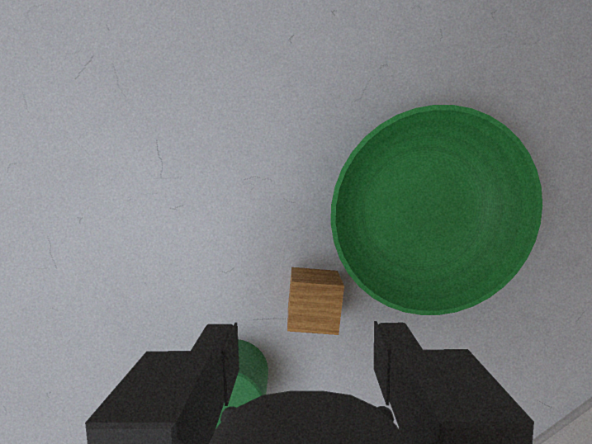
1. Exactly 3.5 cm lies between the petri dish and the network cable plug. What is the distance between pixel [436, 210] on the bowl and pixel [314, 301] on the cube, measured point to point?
~10.2 cm
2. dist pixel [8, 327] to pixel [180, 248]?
~13.4 cm
